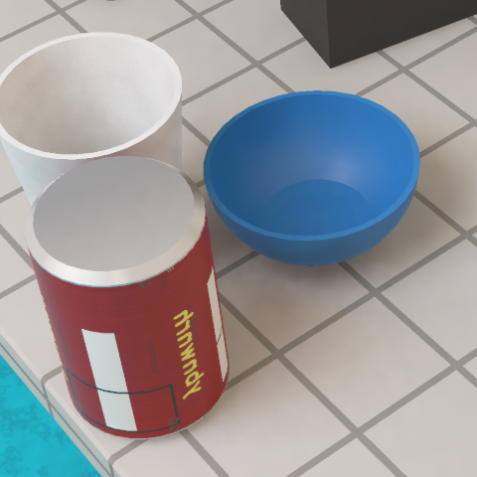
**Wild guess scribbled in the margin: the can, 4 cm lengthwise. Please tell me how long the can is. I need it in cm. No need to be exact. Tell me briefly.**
Approximately 13 cm.

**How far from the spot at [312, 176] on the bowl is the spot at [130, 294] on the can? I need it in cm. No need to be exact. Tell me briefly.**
Just about 20 cm.

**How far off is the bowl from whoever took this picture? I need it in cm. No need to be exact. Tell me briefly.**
Estimated at 76 cm.

